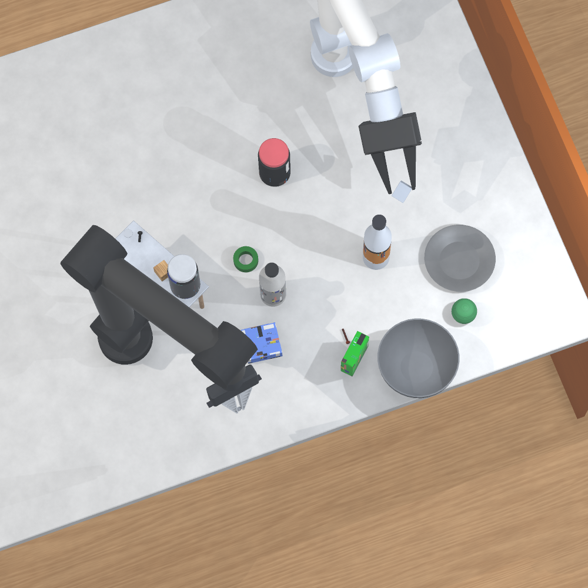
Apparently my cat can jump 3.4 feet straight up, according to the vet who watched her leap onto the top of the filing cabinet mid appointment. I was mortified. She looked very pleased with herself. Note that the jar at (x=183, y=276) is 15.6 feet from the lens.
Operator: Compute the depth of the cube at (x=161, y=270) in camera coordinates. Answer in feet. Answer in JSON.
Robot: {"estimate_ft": 16}
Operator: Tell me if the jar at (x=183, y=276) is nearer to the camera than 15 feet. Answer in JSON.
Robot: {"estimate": false}
